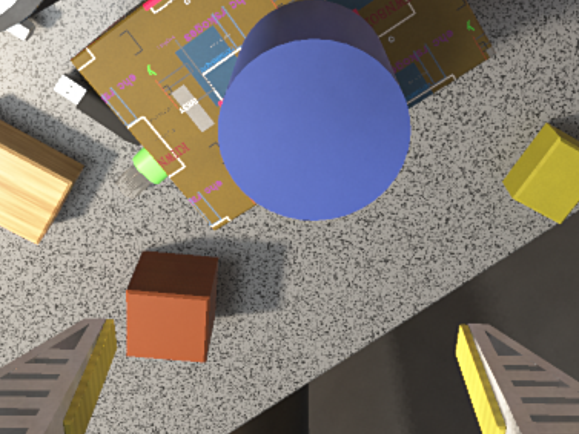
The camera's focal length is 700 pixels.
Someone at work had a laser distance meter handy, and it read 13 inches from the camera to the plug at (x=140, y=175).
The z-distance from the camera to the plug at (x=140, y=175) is 13 inches.
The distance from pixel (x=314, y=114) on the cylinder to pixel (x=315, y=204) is 1.1 inches.
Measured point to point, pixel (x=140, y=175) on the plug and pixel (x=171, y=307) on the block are 2.5 inches apart.
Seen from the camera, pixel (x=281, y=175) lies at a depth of 8.1 inches.
